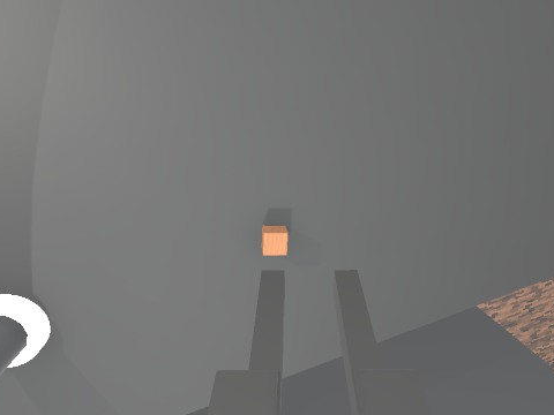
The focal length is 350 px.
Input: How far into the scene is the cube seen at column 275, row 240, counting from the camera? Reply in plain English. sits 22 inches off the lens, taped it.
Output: That's given as 22 inches.
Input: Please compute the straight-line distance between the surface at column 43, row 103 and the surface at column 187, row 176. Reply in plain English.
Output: I get 8.5 inches.
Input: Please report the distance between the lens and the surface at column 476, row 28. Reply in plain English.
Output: 21.3 inches.
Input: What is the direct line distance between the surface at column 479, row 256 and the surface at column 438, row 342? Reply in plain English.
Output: I get 23.2 inches.
